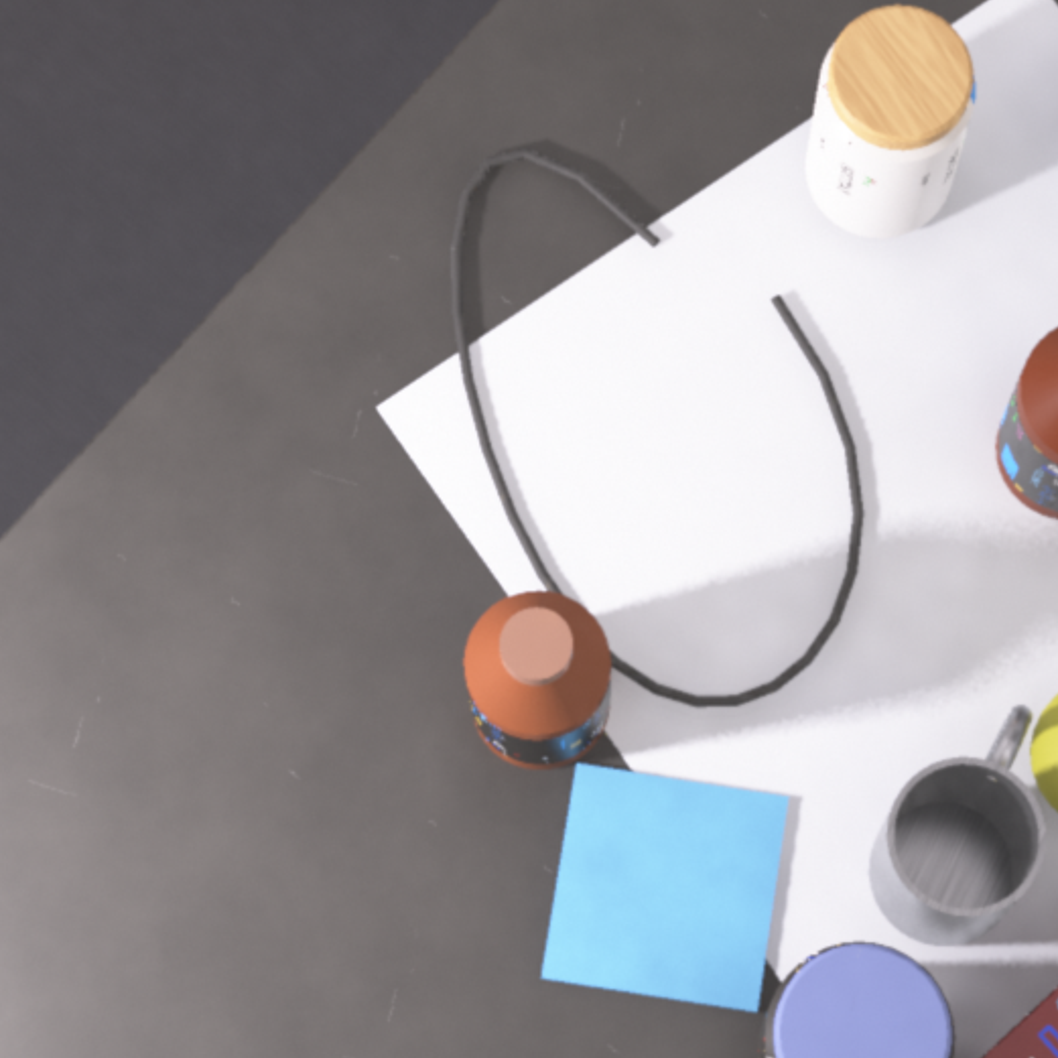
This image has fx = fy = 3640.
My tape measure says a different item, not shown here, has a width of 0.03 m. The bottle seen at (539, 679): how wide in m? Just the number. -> 0.06
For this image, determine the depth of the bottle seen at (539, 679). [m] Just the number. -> 1.49
